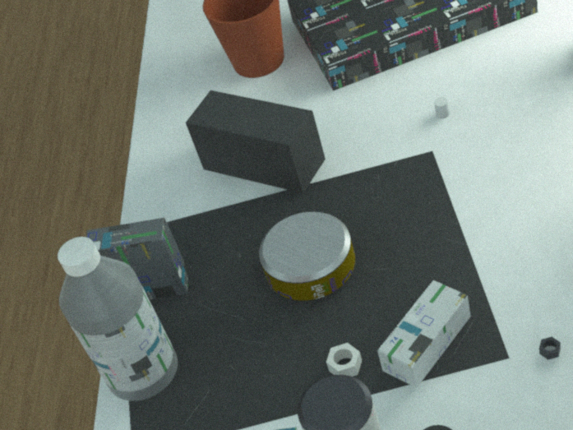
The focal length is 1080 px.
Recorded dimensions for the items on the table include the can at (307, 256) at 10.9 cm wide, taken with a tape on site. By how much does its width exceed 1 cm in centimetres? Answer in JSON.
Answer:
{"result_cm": 9.9}
